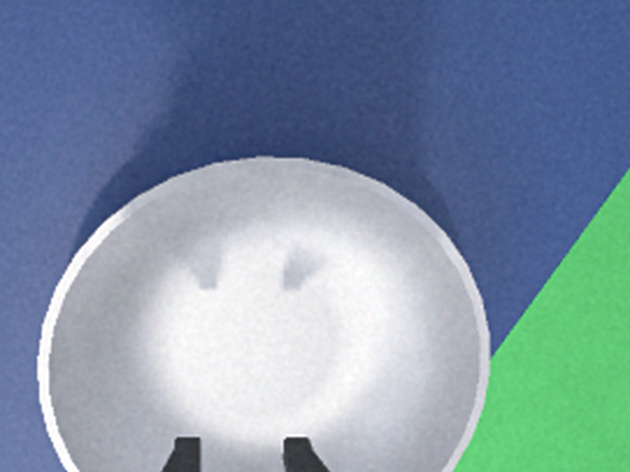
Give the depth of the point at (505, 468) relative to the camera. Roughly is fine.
Roughly 122 cm.

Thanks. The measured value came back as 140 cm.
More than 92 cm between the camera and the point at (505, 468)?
yes

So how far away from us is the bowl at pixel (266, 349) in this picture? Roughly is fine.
The depth is 28 cm.

